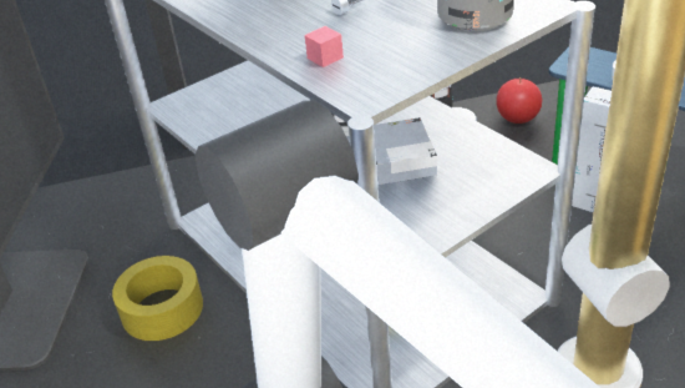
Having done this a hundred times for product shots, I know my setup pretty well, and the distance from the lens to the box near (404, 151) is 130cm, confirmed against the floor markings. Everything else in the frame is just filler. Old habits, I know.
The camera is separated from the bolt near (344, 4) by 114cm.
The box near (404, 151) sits 130cm from the camera.
